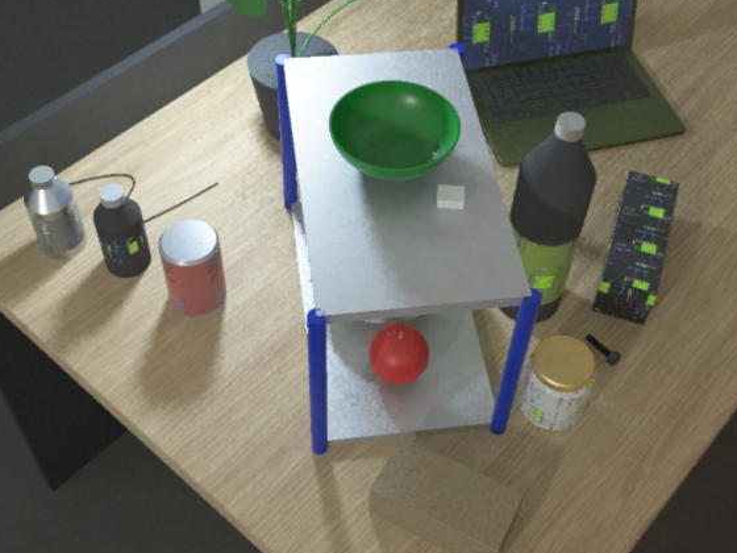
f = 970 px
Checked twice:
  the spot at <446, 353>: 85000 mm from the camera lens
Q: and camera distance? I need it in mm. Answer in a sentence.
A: That 85000 mm doesn't fit this picture. I'd estimate 1204 mm.
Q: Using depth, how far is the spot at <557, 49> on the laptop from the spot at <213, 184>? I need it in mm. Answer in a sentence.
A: The distance is about 602 mm.
